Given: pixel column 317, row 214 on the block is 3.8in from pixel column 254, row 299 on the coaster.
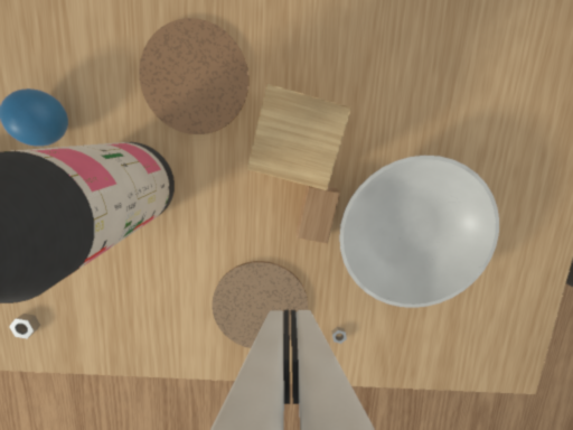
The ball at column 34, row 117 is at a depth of 9in.
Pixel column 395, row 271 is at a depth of 11.2in.
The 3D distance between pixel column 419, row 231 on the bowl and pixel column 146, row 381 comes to 40.3in.
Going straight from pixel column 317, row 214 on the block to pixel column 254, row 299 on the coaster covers 3.8in.
